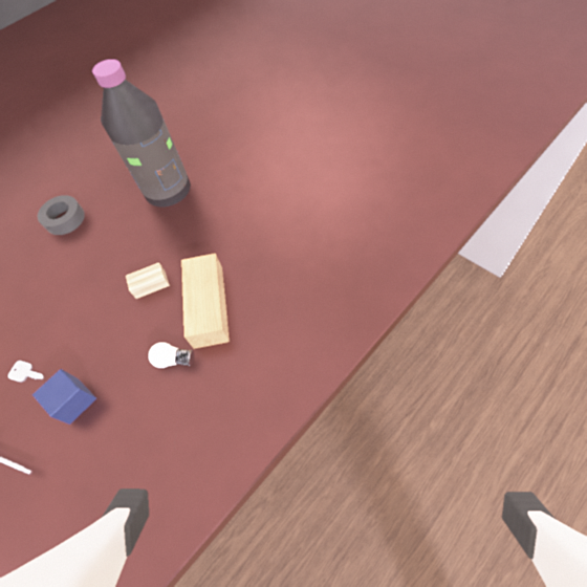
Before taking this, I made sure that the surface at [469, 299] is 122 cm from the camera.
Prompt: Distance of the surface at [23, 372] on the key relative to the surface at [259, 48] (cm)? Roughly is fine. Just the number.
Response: 58

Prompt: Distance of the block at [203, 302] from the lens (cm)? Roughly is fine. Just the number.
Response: 41

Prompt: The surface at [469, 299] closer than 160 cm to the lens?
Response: Yep

